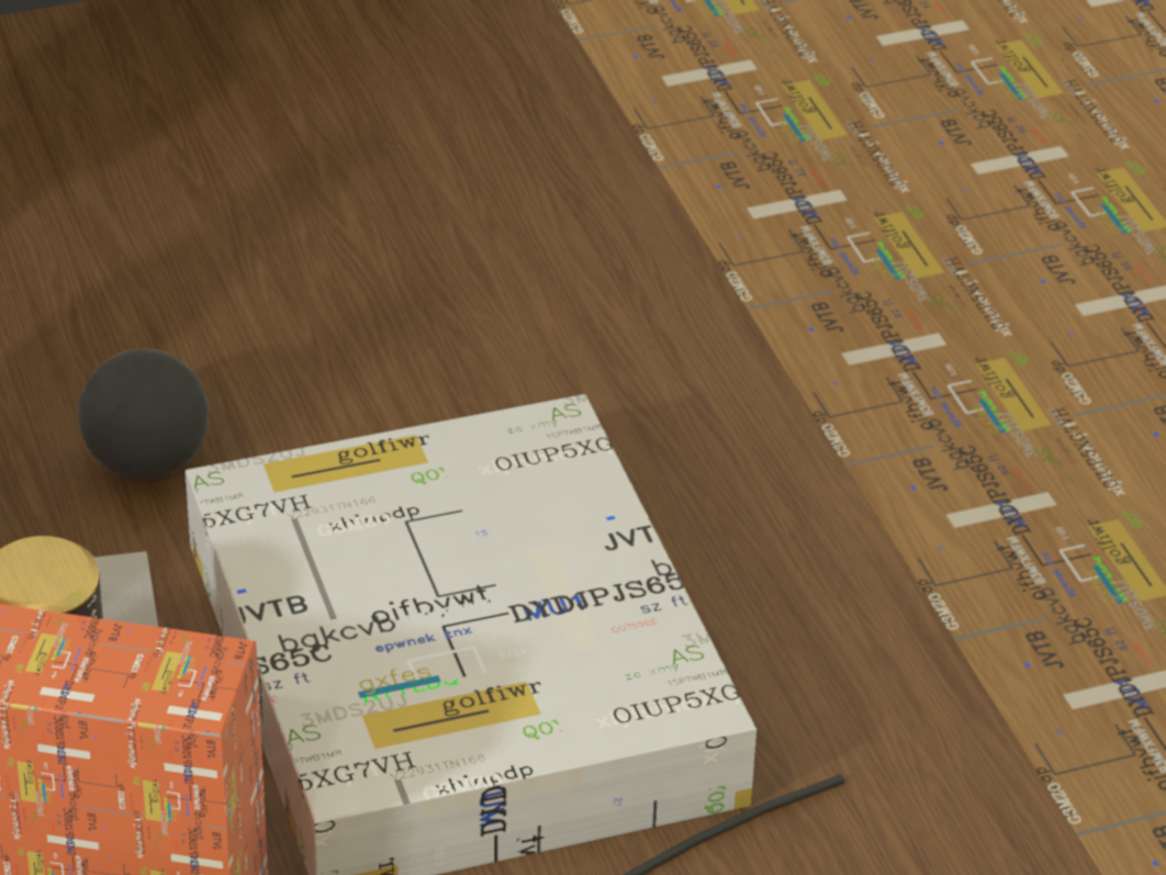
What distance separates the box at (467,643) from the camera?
5.5ft
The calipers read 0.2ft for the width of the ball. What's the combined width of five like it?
1ft
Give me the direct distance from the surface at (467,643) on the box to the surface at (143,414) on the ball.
0.7ft
